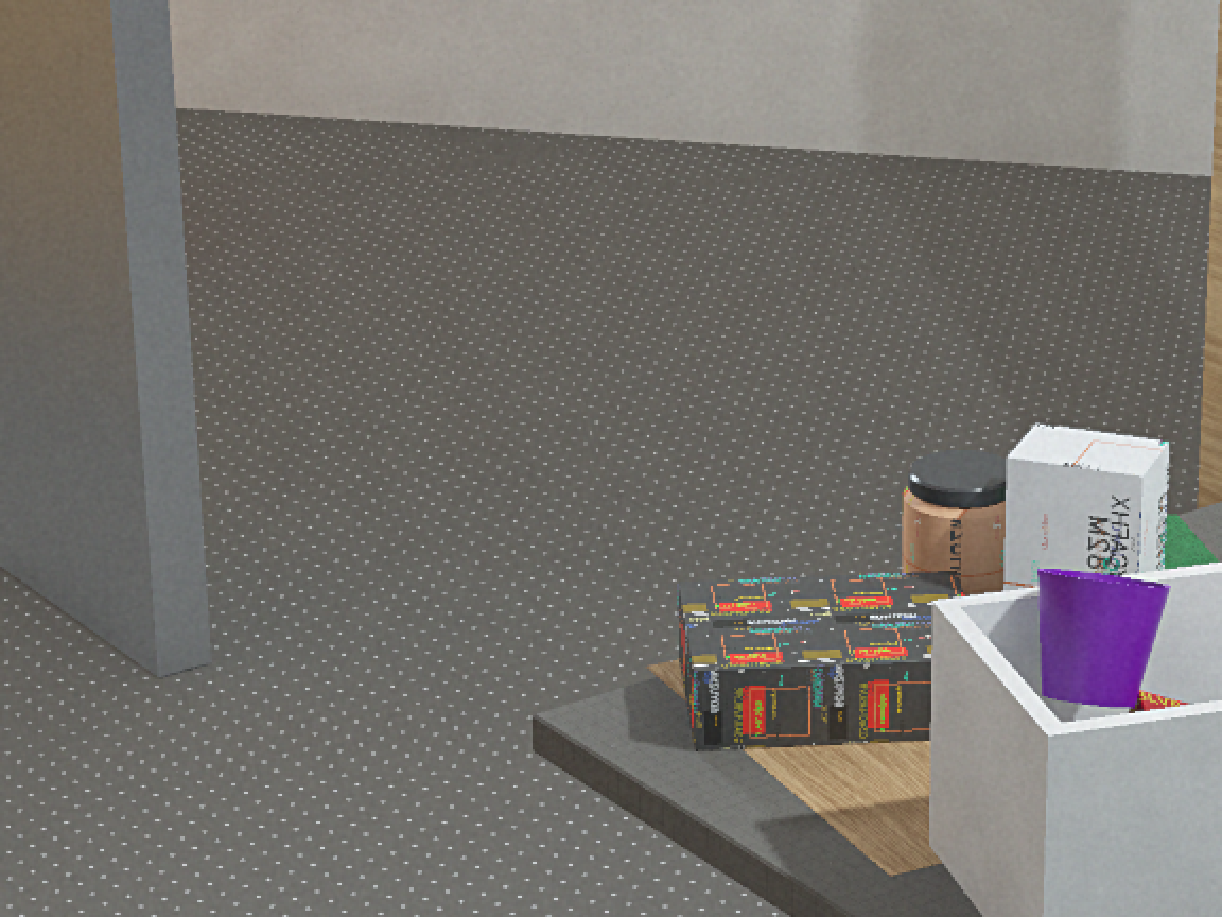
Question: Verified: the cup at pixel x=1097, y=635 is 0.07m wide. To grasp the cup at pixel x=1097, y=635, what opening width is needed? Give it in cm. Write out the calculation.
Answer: Real size ≈ 7.0 cm (given)
No estimate is needed, so the answer is 7.0 cm.
